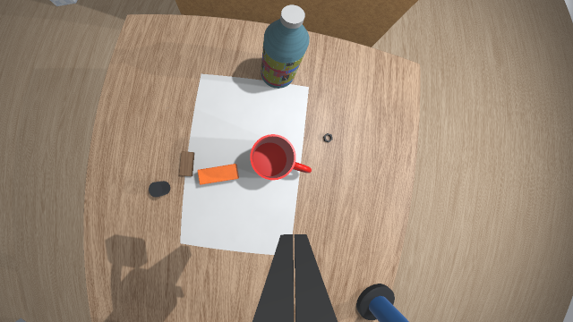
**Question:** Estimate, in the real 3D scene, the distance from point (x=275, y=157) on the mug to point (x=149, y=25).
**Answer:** ~41.4 cm

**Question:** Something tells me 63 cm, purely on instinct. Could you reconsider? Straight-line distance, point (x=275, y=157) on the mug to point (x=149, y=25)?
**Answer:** ~41.4 cm

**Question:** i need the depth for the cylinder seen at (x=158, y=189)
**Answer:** ~41.3 cm

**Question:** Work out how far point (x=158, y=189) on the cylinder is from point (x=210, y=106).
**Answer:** ~18.5 cm

